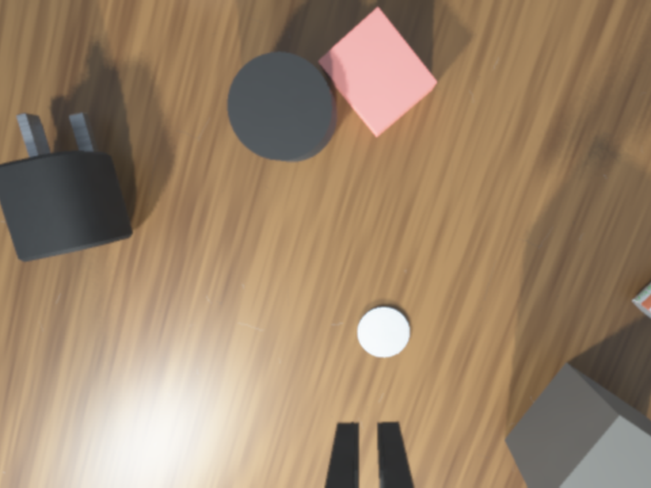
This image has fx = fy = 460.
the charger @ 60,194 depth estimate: 19.6 cm
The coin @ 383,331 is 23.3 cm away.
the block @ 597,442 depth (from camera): 17.9 cm
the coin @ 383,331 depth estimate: 23.3 cm
